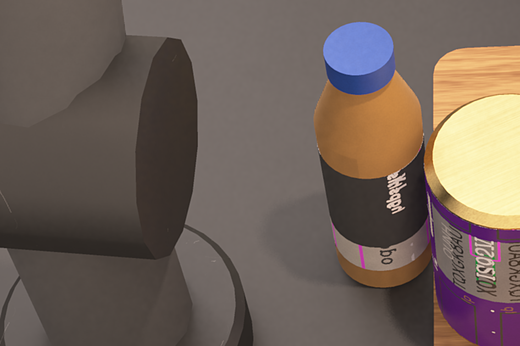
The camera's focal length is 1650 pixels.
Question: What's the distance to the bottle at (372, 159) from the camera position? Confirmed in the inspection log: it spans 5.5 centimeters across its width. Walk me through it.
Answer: Actual size = 5.5 cm (from the question)
Edges: (319, 160), (424, 149)
Size in pixels = √((424 − 319)² + (160 − 149)²) = 106 px
Depth = focal length × actual size ÷ size in pixels = 1650 × 5.5 ÷ 106 = 85.6 cm
